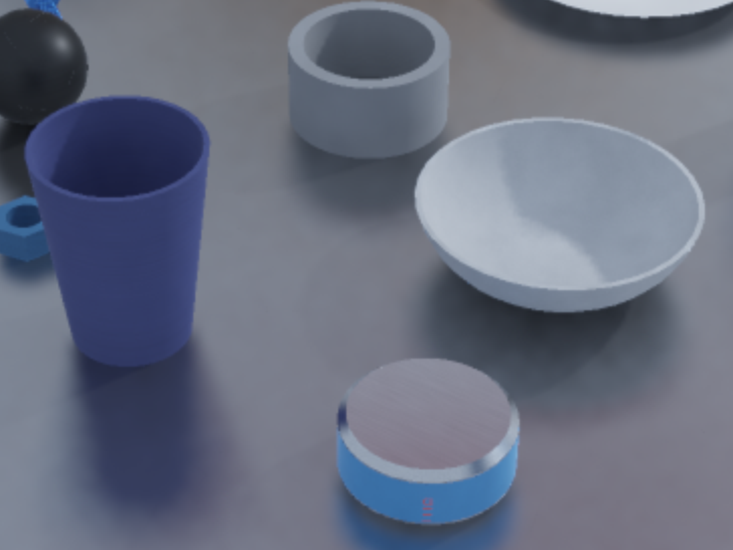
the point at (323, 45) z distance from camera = 122 centimetres
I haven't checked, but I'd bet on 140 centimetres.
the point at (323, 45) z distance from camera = 122 centimetres
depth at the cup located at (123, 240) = 98 centimetres
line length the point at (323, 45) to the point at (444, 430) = 34 centimetres
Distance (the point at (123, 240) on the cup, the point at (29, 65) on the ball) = 22 centimetres
